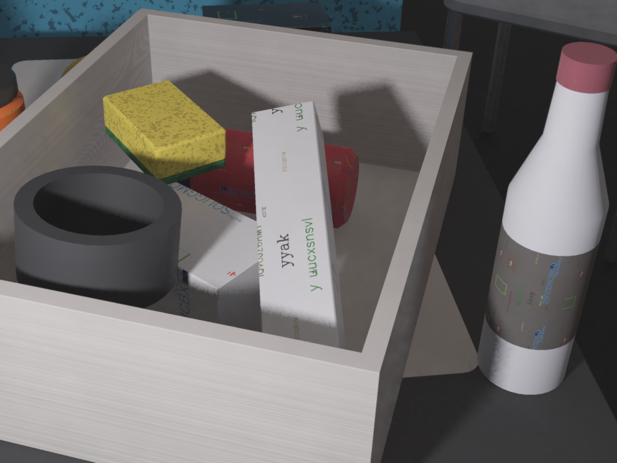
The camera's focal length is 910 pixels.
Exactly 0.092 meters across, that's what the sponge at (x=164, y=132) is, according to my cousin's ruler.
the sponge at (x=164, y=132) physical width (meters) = 0.092
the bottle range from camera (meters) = 0.743
